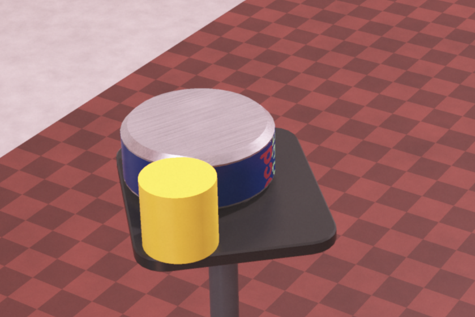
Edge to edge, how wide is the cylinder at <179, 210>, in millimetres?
39
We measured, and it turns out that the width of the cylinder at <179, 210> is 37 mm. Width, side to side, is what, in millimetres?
37
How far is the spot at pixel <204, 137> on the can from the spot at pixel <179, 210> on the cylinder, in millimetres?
65
